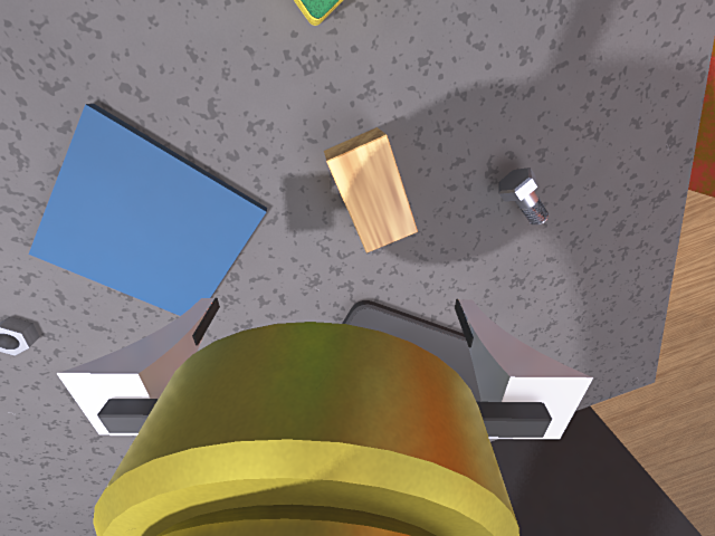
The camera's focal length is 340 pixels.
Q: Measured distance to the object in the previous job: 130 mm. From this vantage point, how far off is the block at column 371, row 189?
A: 169 mm
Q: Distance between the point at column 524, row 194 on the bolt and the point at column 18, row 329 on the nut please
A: 304 mm
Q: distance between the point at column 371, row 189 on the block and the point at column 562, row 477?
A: 531 mm
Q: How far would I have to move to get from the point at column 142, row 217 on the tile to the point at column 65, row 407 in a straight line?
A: 174 mm
